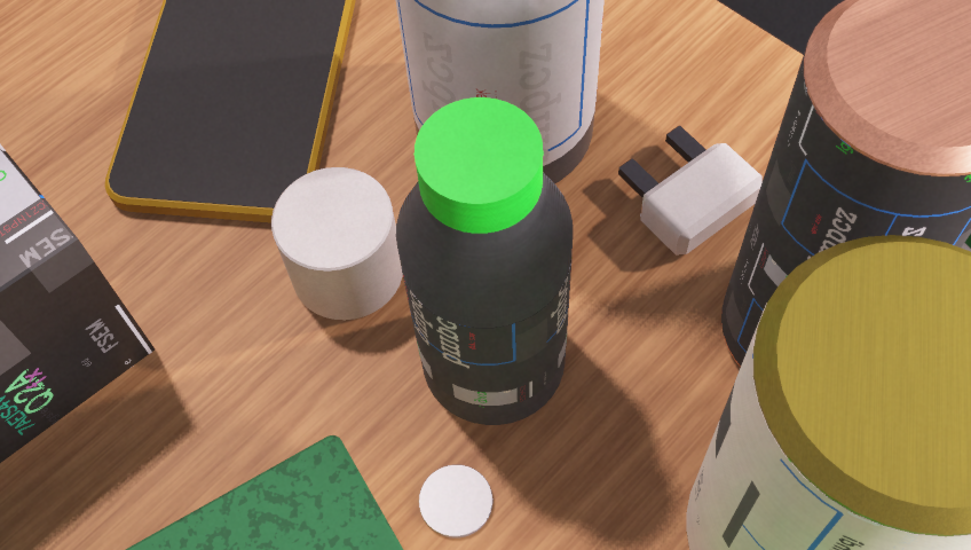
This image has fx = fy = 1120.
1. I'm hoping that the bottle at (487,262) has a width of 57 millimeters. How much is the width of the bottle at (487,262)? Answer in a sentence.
The bottle at (487,262) measures 43 millimeters across.
